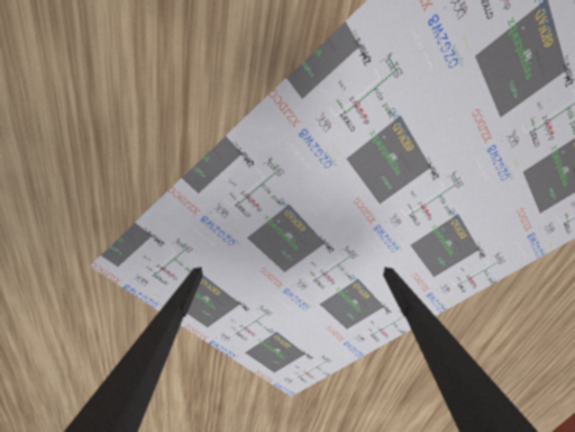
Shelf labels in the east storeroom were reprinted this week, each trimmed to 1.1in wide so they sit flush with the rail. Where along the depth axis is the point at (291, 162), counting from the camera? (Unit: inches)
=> 5.8in
